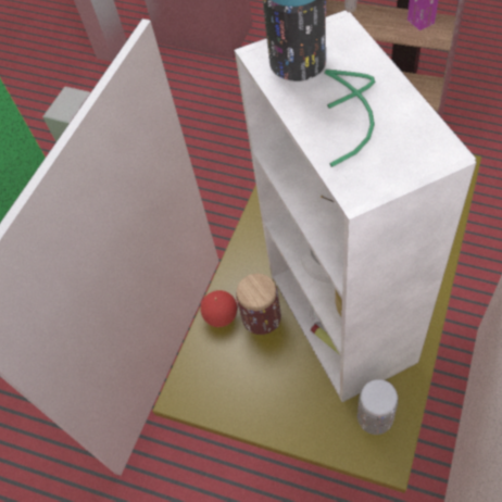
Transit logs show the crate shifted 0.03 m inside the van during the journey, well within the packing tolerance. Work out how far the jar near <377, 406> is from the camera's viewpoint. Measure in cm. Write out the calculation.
True size ≈ 6.7 cm
Opposite edges: (358, 404), (396, 409)
Size in pixels = √((396 - 358)² + (409 - 404)²) = 38 px
Focal length ≈ 650 px
Distance from the camera = focal length · true size / size in pixels = 650 · 6.7 / 38 = 114.6 cm
